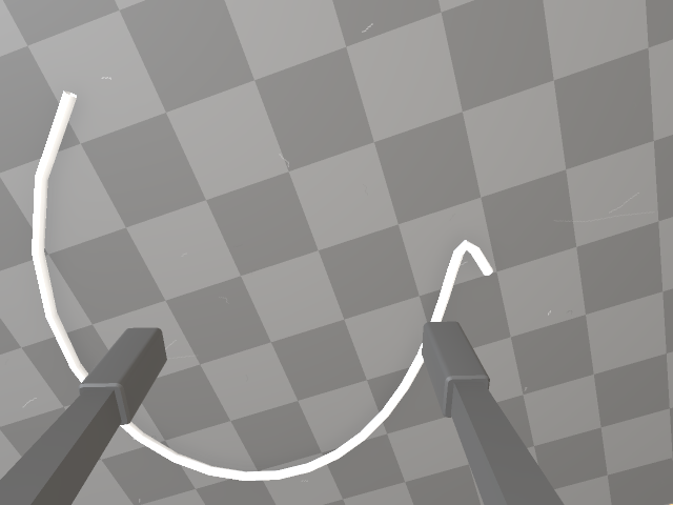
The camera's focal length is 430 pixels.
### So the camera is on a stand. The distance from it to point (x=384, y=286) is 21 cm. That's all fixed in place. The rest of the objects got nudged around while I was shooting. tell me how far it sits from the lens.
21 cm

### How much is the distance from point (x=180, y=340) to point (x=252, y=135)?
10.8 cm

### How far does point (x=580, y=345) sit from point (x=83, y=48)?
26.6 cm

